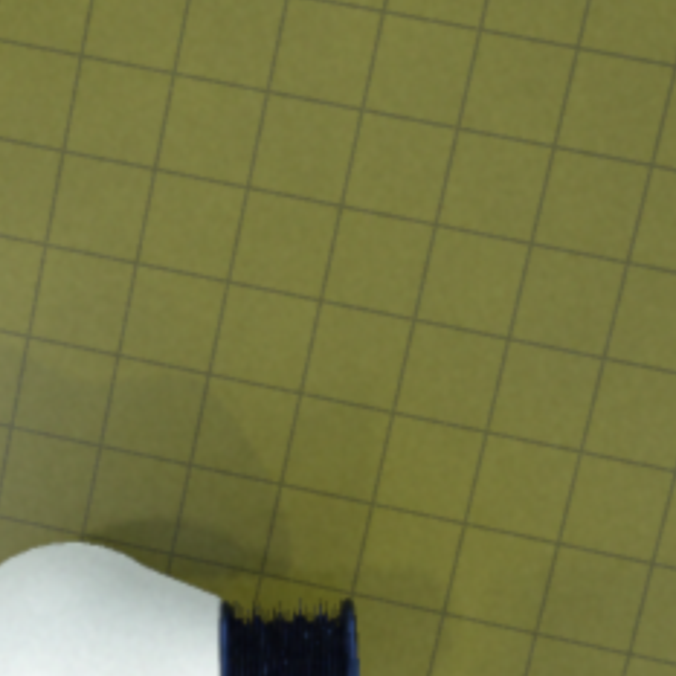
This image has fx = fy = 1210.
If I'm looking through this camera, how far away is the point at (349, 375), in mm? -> 168mm
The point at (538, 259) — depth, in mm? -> 170mm
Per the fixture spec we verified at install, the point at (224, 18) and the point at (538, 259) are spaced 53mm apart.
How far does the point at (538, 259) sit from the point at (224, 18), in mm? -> 53mm
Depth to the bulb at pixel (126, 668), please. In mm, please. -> 137mm
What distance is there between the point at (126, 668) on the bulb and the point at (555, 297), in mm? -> 76mm
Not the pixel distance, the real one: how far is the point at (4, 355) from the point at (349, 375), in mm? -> 48mm
